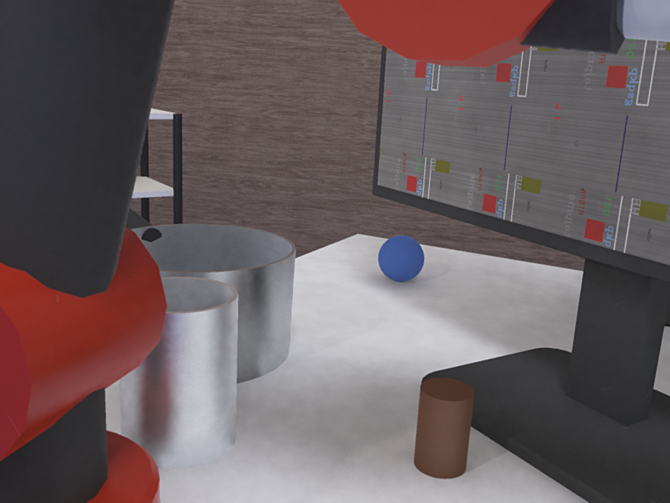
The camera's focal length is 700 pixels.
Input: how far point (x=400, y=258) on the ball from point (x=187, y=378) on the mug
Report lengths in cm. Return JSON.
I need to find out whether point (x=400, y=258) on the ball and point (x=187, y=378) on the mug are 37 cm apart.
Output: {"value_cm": 44.5}
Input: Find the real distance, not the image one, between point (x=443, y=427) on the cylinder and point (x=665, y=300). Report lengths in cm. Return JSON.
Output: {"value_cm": 18.9}
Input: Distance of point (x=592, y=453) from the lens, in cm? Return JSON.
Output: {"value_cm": 46}
